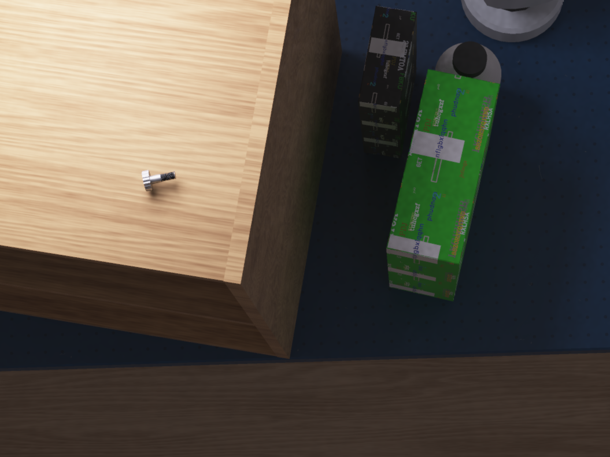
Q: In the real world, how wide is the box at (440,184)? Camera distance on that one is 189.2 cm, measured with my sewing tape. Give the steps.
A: Distance from the camera = 189.2 cm (given)
Opposite edges: (403, 176), (477, 192)
Size in pixels = √((477 - 403)² + (192 - 176)²) = 76 px
Focal length ≈ 1630 px
True size = distance from the camera × size in pixels / focal length = 189.2 × 76 / 1630 = 8.8 cm
